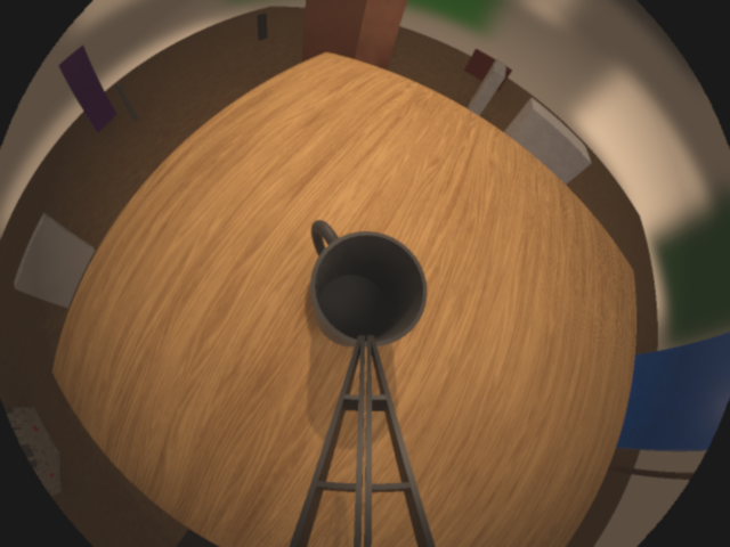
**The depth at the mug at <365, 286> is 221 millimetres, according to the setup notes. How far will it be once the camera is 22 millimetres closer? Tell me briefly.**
That comes to 199 millimetres.

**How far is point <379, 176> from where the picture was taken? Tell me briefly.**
The camera is 269 millimetres from point <379, 176>.

